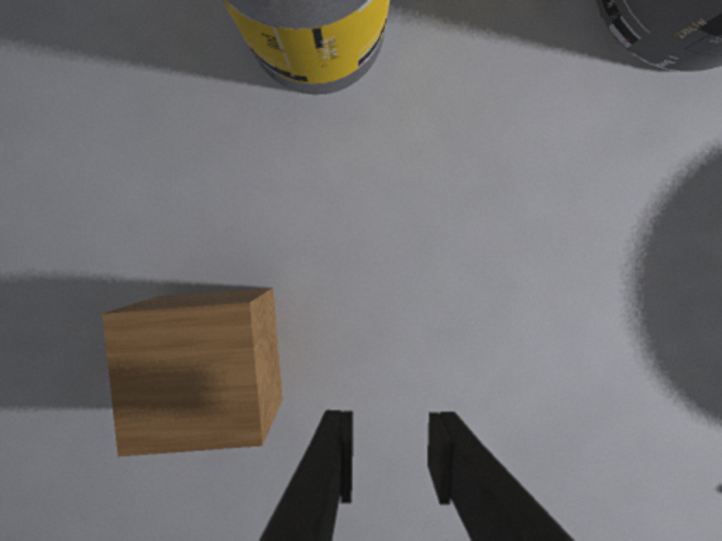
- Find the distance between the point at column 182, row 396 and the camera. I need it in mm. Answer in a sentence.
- The camera is 159 mm from the point at column 182, row 396.
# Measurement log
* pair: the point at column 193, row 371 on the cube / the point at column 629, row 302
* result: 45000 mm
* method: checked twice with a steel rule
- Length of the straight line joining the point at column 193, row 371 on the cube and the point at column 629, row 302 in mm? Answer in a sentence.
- It looks closer to 162 mm, so I'd double-check that 45000 mm.
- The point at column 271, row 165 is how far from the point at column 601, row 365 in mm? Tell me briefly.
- Estimated: 149 mm.
